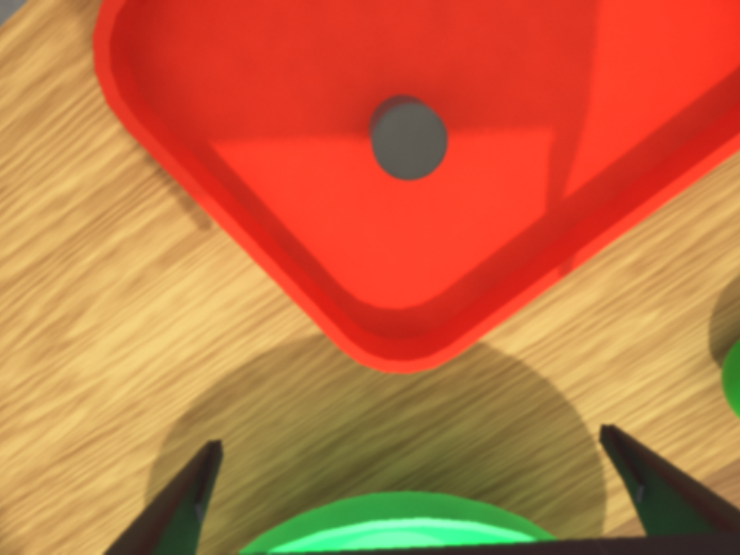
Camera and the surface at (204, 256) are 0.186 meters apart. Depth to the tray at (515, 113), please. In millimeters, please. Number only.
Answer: 171
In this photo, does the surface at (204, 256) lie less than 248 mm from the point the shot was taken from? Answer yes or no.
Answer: yes
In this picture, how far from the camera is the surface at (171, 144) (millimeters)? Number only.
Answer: 164
